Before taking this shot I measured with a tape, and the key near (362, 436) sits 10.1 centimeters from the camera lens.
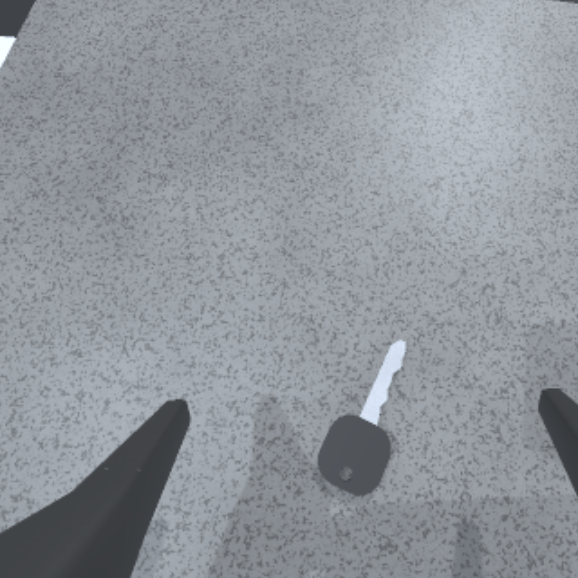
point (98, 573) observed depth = 6 centimeters
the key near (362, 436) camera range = 10.1 centimeters
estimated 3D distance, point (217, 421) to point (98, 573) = 5 centimeters
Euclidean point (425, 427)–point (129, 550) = 6.5 centimeters
